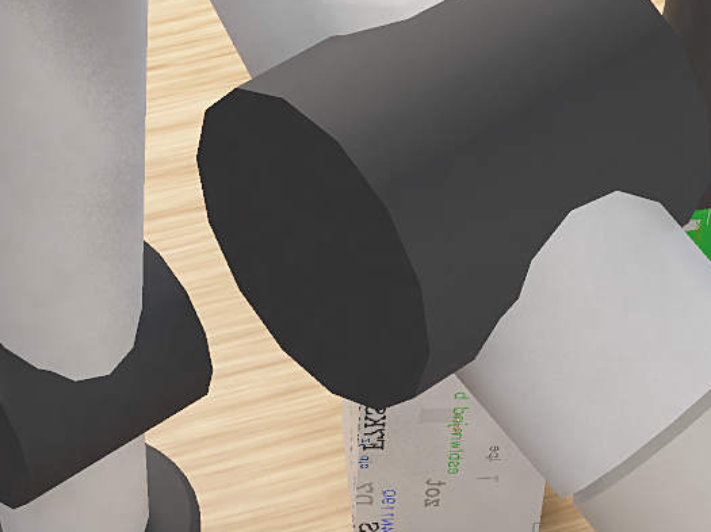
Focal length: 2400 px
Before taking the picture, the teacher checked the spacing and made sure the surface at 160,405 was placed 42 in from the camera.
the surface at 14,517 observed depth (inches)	44
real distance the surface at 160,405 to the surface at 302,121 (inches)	19.2
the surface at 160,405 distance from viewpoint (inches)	42
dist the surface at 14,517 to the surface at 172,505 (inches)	3.4
